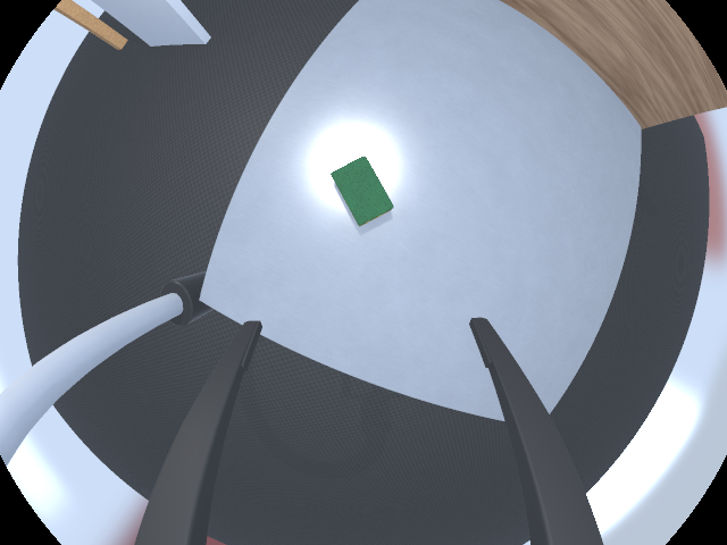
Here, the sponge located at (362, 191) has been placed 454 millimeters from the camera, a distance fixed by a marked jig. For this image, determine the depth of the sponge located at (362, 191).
454 millimeters
